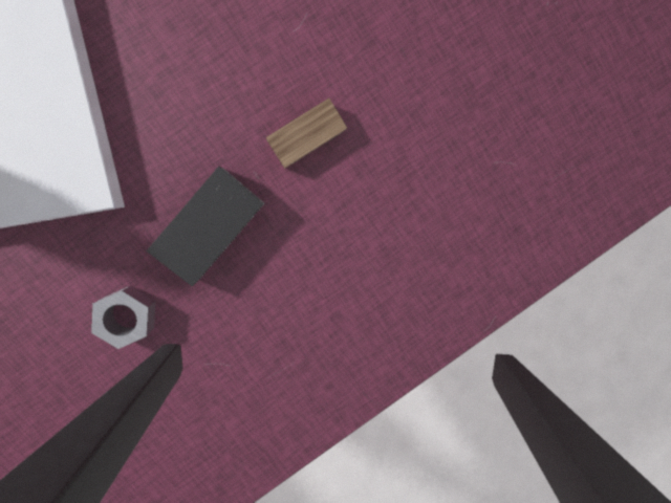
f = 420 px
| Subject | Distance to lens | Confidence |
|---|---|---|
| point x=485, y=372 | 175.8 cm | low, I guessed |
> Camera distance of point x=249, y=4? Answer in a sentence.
The range from the camera to point x=249, y=4 is 31.7 cm.
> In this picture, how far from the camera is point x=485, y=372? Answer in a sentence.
The camera is separated from point x=485, y=372 by 131.9 cm.
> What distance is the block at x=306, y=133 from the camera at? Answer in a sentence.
Seen from the camera, the block at x=306, y=133 lies at a depth of 31.7 cm.
